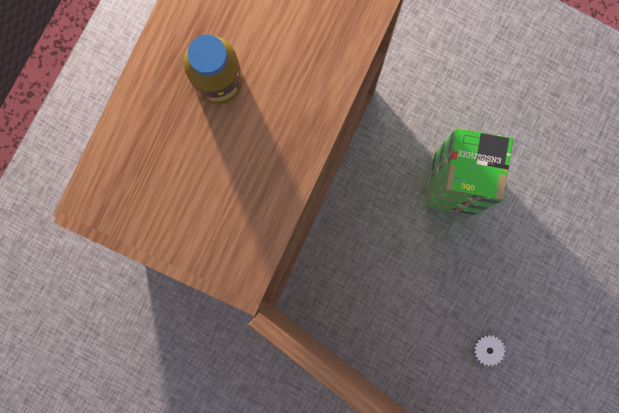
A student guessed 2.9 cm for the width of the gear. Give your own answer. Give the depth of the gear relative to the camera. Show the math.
Physical size ≈ 3.9 cm
Edge pixels: (474, 350), (504, 350)
Size in the image = 504 − 474 = 30 px
Focal length ≈ 1010 px
Distance from the camera = focal length × physical size / size in the image = 1010 × 3.9 / 30 = 131.3 cm
